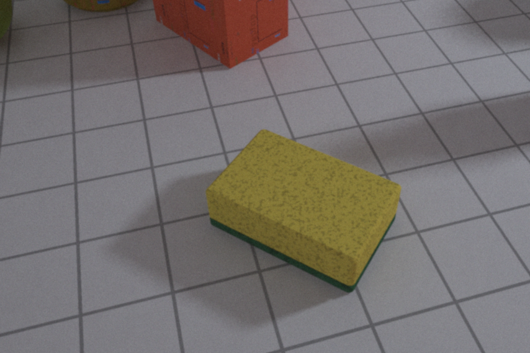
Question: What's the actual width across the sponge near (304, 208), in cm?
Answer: 6.5 cm.

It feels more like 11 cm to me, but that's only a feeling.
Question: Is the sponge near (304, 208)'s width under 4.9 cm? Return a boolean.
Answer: False

